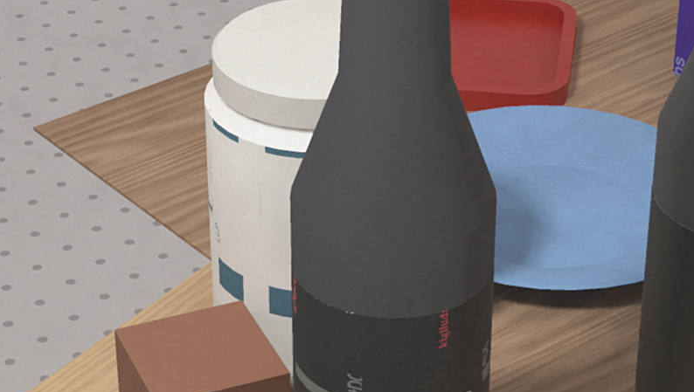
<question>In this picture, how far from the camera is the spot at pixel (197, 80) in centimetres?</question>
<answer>96 centimeters</answer>
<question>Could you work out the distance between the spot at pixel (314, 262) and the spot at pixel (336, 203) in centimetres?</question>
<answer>2.2 centimeters</answer>
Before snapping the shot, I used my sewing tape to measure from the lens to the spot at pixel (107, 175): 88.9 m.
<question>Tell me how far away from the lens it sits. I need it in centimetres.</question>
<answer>About 88.9 centimeters, going by the photo. Is 88.9 m a typo?</answer>
